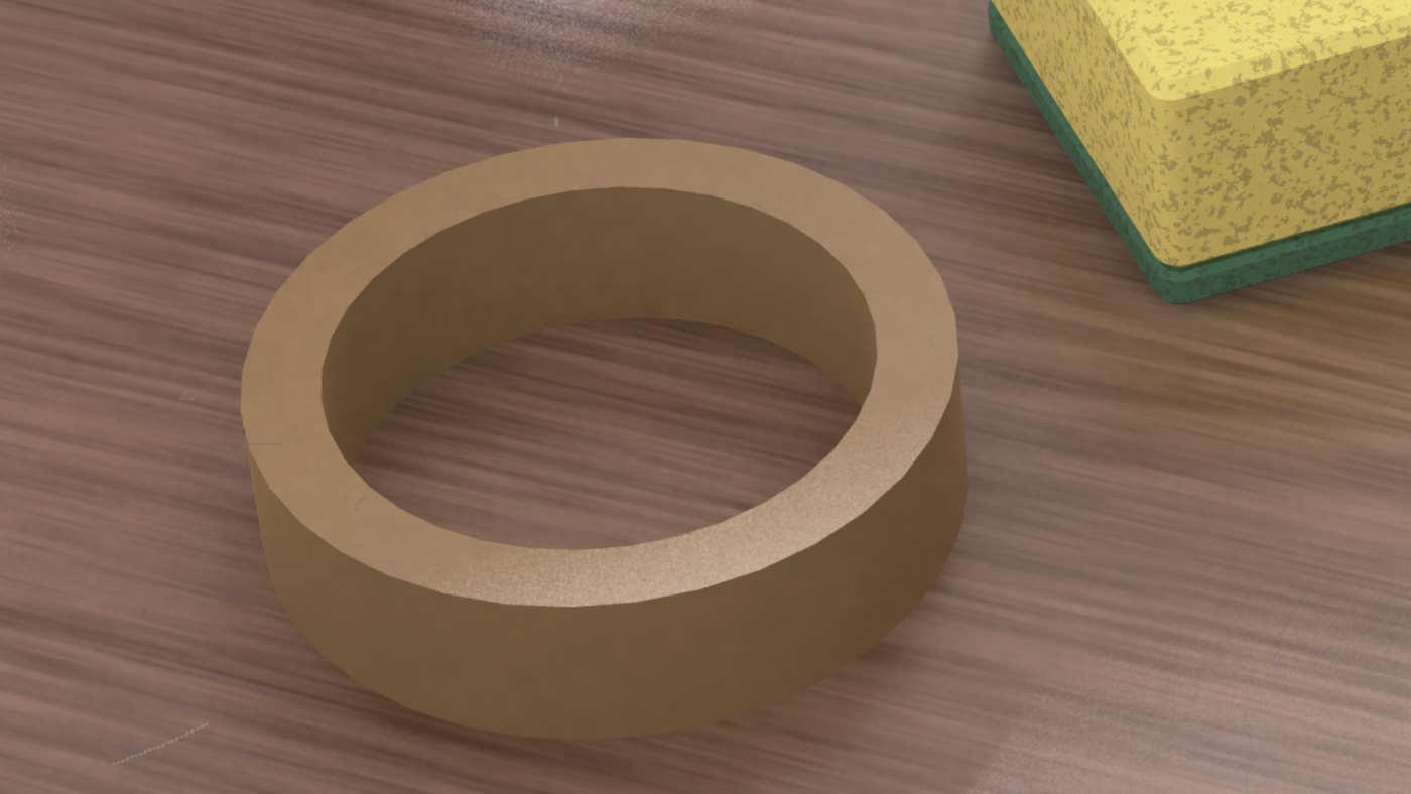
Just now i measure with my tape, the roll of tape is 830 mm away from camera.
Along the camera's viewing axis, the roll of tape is 830 mm out.
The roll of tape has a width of 91 mm.
